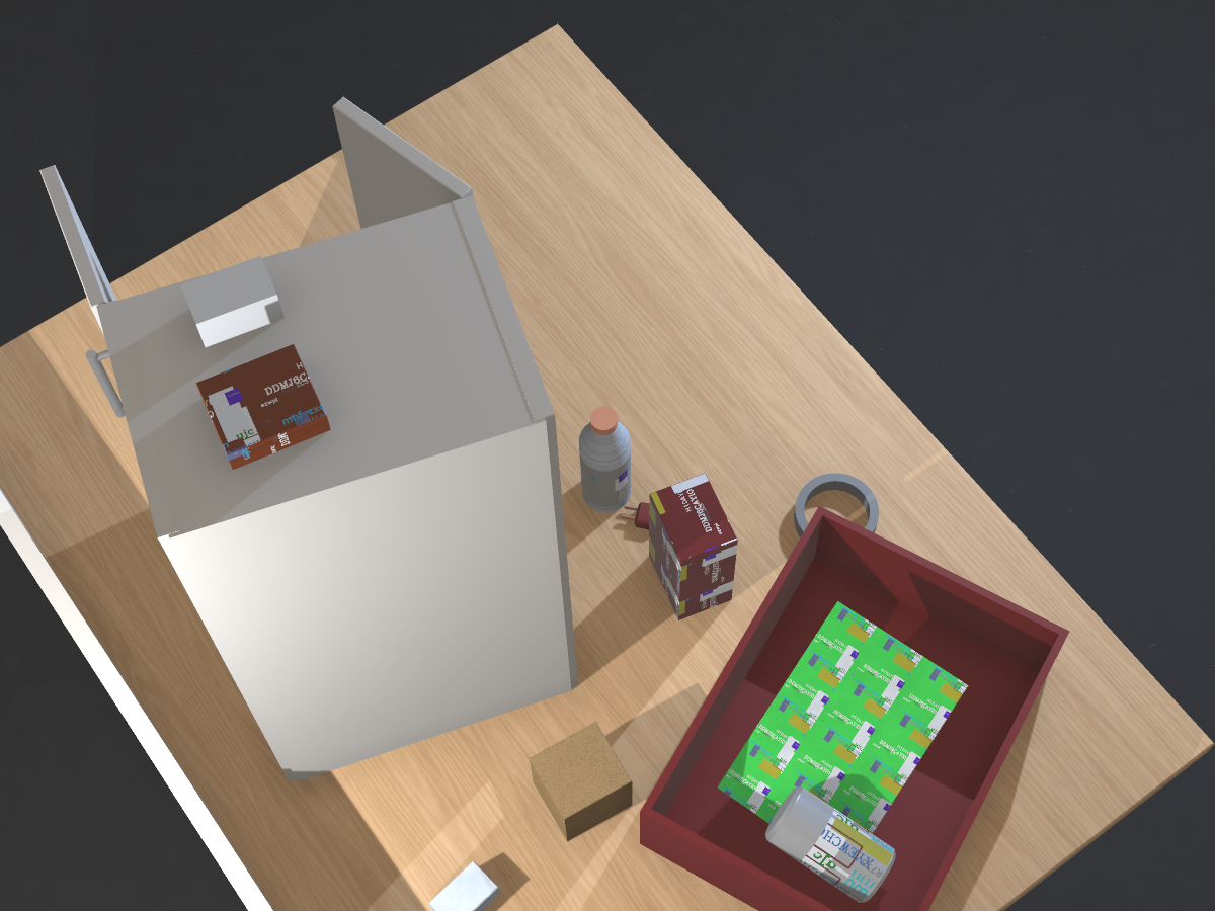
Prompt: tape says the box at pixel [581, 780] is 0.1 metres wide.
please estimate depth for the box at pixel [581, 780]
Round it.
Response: About 2.3 metres.

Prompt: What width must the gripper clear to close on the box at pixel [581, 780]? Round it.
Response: 0.1 metres.

